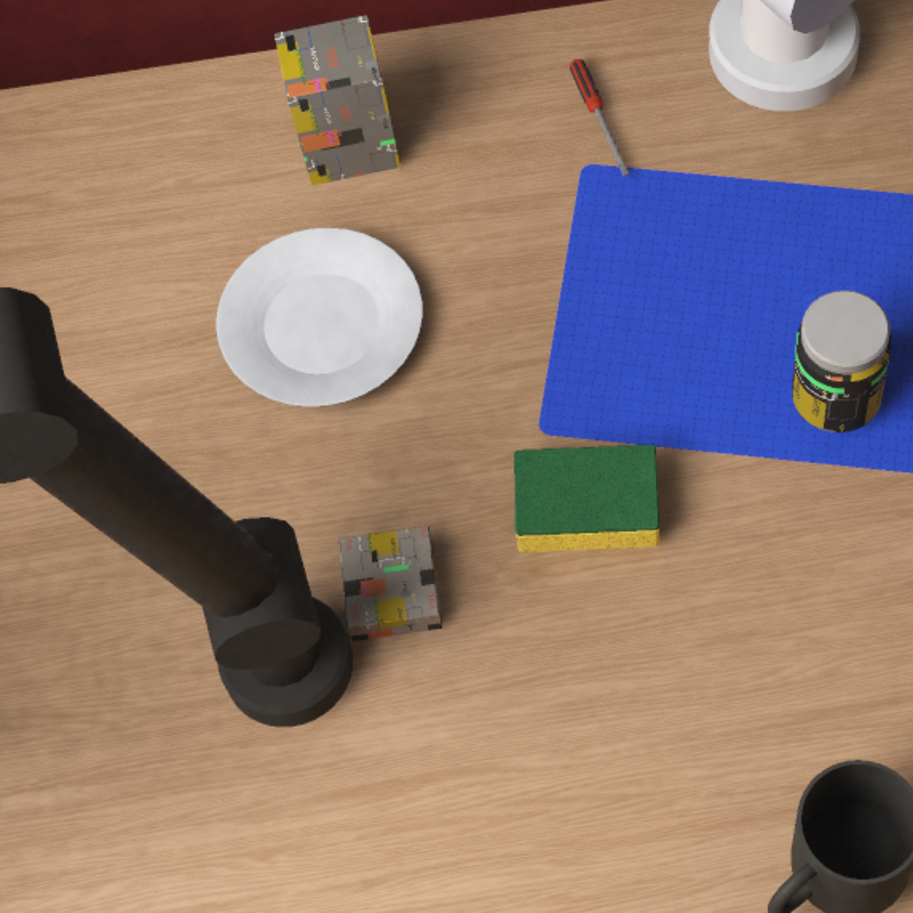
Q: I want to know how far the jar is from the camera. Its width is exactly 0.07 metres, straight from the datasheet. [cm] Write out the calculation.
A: True size: about 7.0 cm, as given
Edges: (795, 354), (887, 369)
Size in the image = sqrt((887 - 795)^2 + (369 - 354)^2) = 93 px
Focal length: about 2120 px
Distance = focal length * true size / size in the image = 2120 * 7.0 / 93 = 159.6 cm
